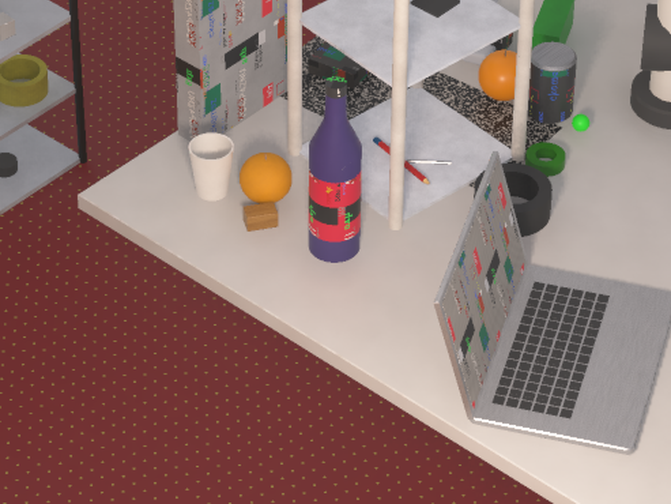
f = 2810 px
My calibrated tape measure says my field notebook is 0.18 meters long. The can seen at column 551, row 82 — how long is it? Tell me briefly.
Roughly 0.13 meters.
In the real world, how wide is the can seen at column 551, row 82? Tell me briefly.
0.07 meters or so.
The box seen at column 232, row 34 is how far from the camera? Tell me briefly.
Estimated at 4.23 meters.
